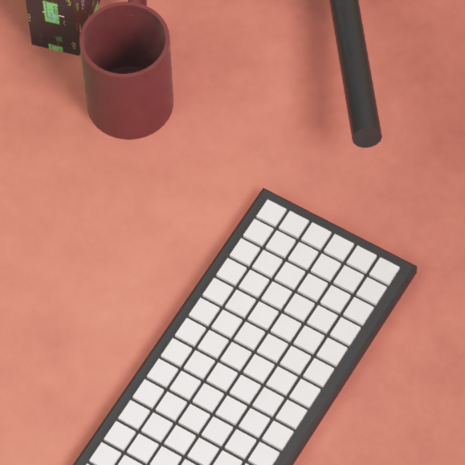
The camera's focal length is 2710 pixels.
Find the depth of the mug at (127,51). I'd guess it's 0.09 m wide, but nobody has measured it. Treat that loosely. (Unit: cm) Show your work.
Real span ≈ 6.5 cm
Edge pixels: (83, 67), (170, 57)
Span in the image = √((170 - 83)² + (67 - 57)²) = 88 px
Distance from the camera = focal length × real span / span in the image = 2710 × 6.5 / 88 = 200.2 cm
